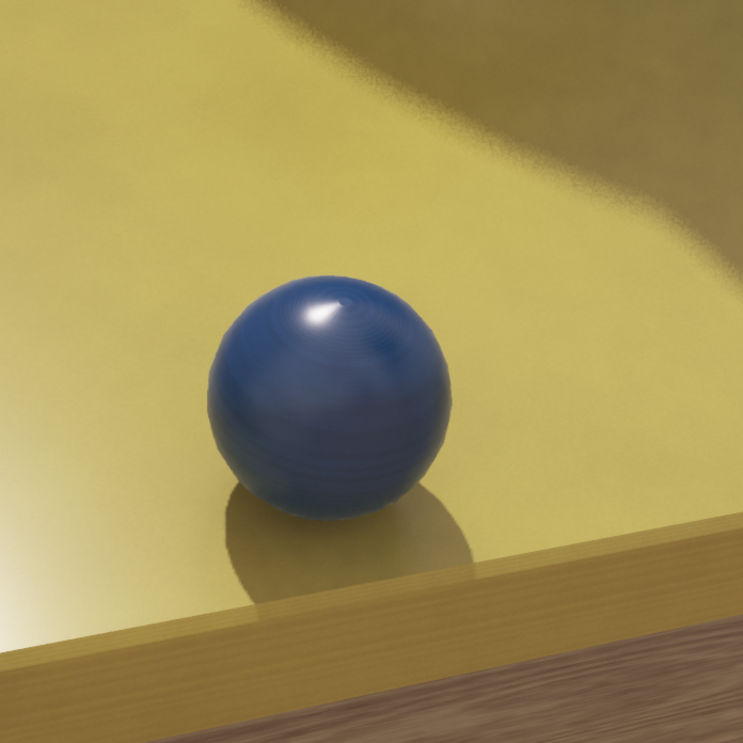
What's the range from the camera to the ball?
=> 243 mm
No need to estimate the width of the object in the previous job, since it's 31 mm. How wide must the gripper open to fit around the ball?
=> 38 mm
